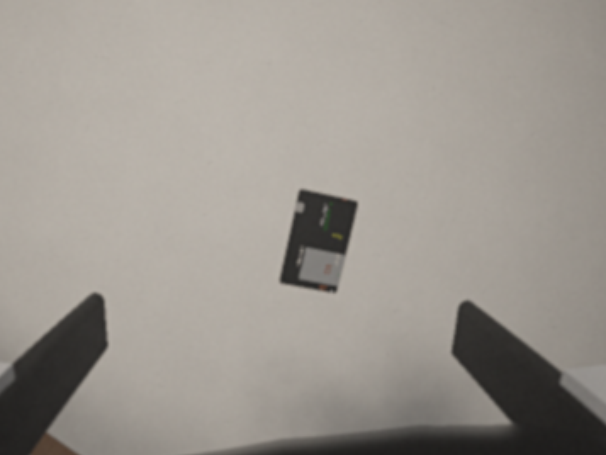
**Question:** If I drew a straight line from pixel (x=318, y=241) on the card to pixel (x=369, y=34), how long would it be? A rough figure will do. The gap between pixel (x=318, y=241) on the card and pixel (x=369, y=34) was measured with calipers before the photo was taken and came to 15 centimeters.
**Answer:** 15 centimeters

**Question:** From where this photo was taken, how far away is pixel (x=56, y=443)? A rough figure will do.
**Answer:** 84 centimeters

